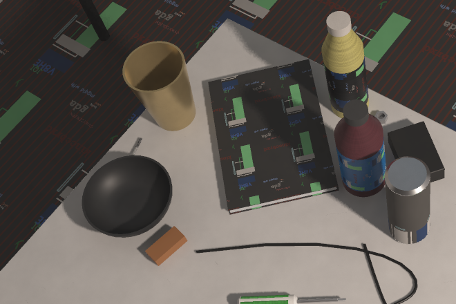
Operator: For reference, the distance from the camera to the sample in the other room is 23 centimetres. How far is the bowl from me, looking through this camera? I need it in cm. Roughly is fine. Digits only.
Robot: 113
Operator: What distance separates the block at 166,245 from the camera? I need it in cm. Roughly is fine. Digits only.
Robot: 108
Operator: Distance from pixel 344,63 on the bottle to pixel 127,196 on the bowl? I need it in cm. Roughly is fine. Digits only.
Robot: 35
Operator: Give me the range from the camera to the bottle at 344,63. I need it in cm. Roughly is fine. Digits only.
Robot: 104
